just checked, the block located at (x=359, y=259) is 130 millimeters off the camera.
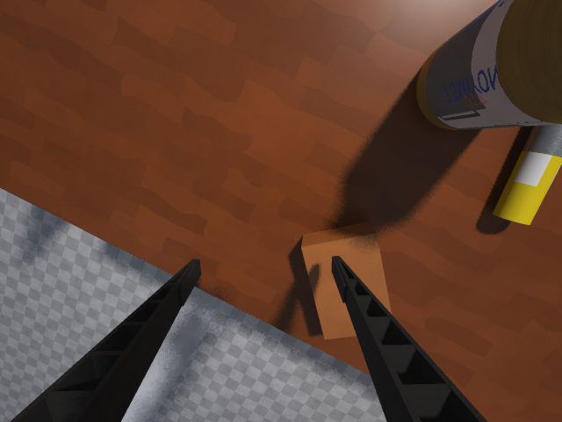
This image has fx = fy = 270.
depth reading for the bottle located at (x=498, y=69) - 68 millimeters
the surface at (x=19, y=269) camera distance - 804 millimeters
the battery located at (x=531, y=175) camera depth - 115 millimeters
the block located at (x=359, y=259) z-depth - 130 millimeters
